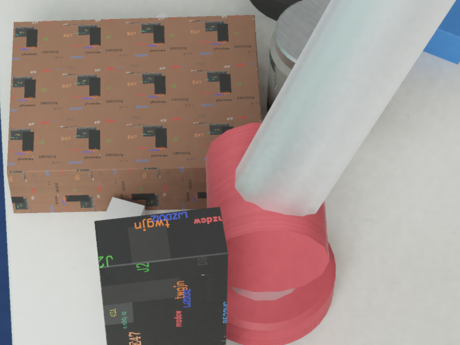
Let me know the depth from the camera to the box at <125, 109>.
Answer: ~4.4ft
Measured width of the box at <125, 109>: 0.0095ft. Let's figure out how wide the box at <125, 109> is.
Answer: 0.0095ft can't be right. It looks like about 0.7ft.
